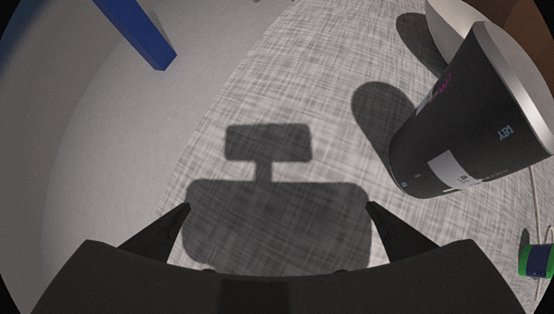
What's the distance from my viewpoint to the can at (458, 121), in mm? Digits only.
50
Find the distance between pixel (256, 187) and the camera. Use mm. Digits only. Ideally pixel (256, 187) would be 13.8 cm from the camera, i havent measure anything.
148
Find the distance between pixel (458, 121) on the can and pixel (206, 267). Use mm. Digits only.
193
